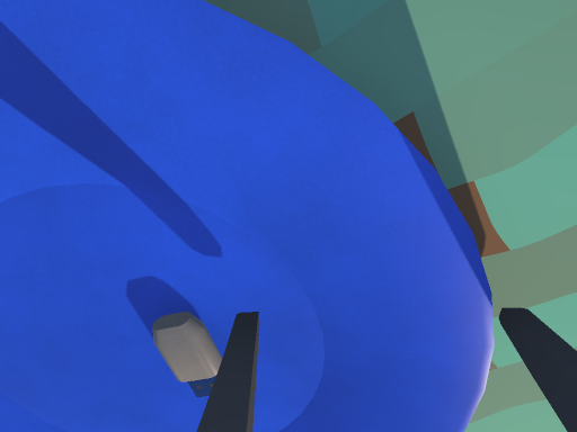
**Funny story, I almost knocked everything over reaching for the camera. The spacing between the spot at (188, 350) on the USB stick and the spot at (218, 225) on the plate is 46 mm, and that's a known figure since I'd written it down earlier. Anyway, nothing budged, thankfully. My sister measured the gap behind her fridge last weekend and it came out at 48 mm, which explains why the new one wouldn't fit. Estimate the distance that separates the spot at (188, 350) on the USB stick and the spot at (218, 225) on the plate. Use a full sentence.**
A straight line from the spot at (188, 350) on the USB stick to the spot at (218, 225) on the plate would be 46 mm long.

